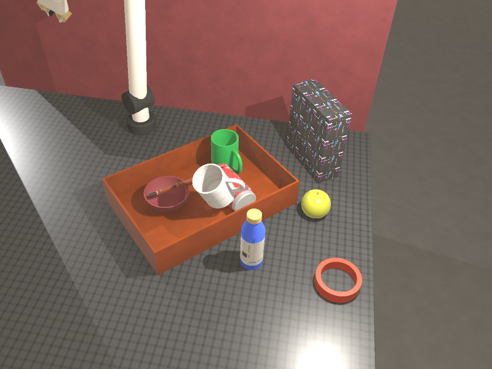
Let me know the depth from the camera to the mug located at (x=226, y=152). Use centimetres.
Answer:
120 cm
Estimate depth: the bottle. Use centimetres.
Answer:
99.1 cm
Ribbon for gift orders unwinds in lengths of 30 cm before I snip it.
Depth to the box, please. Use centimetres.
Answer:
117.7 cm
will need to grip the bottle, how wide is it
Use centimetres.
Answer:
4.6 cm
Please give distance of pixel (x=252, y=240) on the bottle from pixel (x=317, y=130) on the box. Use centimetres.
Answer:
34.5 cm
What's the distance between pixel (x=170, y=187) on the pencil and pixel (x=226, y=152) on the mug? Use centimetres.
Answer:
16.1 cm
